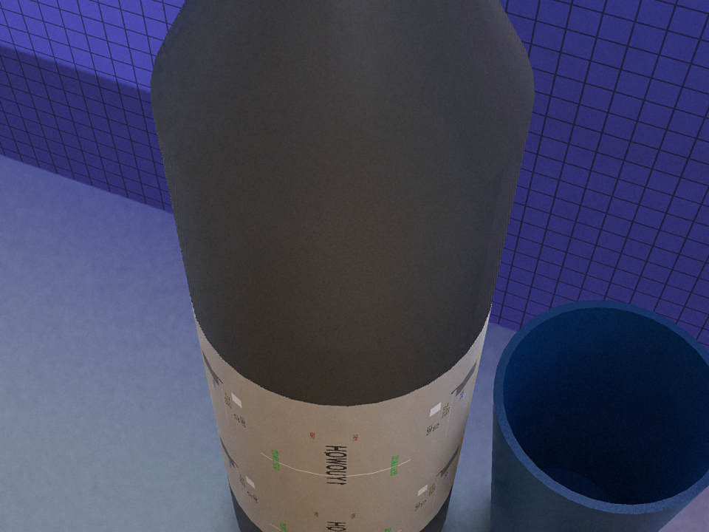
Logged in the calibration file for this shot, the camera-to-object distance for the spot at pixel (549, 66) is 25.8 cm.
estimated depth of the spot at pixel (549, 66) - 25.8 cm.
